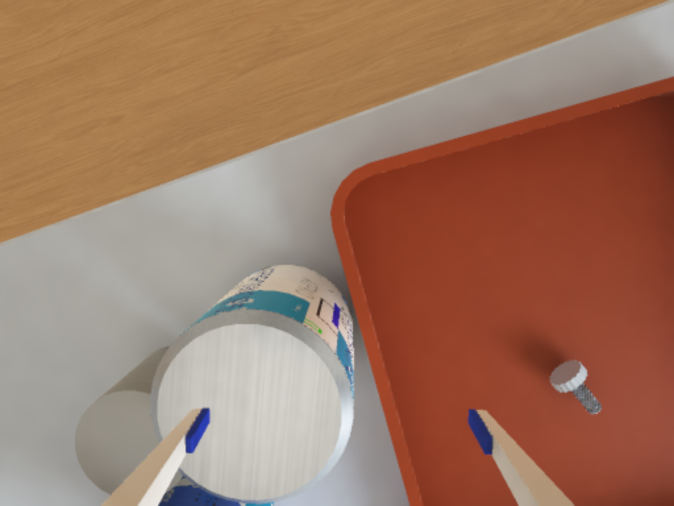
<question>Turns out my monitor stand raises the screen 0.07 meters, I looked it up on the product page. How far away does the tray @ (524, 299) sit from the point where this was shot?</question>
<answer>approximately 0.281 meters</answer>
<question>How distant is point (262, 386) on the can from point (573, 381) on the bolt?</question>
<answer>approximately 0.174 meters</answer>
